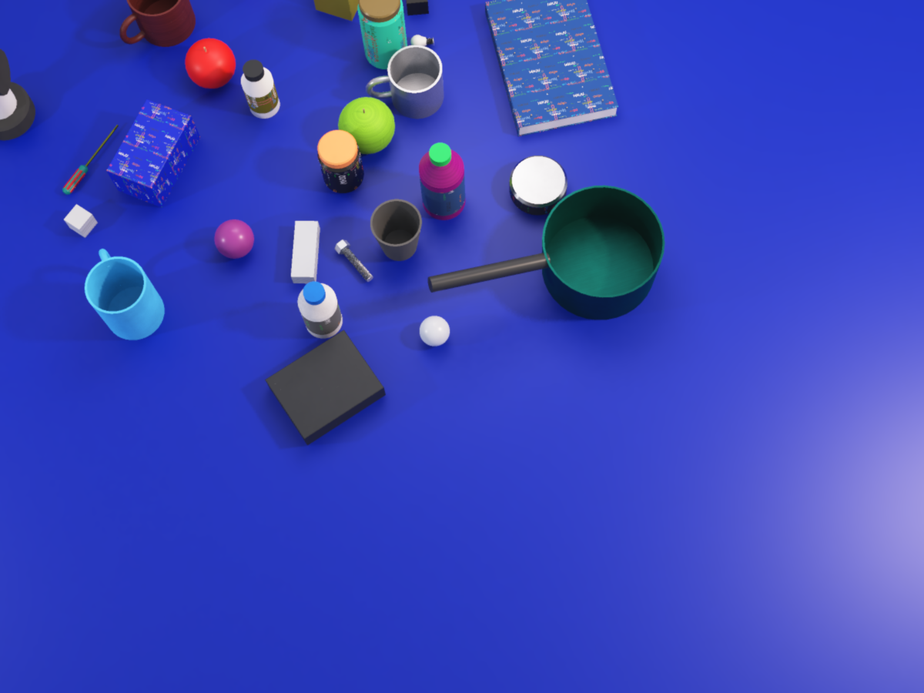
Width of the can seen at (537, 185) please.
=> about 0.08 m
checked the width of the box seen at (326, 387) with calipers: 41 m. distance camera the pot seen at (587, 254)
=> about 1.92 m
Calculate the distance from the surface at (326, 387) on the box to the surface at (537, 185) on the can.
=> about 0.43 m
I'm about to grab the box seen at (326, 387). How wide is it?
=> 41 m can't be right. It looks like about 0.13 m.
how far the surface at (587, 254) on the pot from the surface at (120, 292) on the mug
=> about 0.68 m
